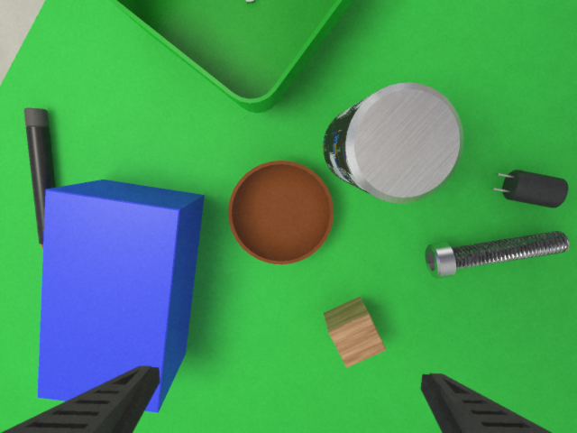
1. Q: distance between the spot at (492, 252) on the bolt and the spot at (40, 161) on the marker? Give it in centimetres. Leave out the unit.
38.8
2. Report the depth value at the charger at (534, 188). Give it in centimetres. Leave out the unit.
30.3
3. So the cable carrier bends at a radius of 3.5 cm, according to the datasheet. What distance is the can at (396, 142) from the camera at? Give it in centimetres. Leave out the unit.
19.9
